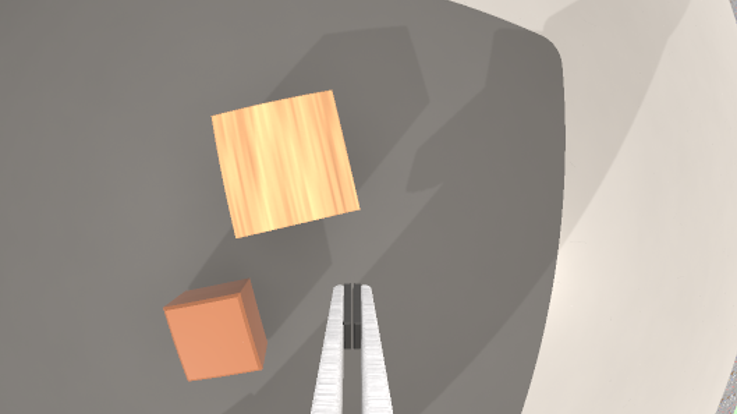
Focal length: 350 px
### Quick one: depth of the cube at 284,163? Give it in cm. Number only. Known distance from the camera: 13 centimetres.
13

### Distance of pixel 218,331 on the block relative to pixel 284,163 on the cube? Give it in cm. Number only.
7.9

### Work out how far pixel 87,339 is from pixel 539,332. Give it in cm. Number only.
29.9

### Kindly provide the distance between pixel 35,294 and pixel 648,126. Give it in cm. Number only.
50.8

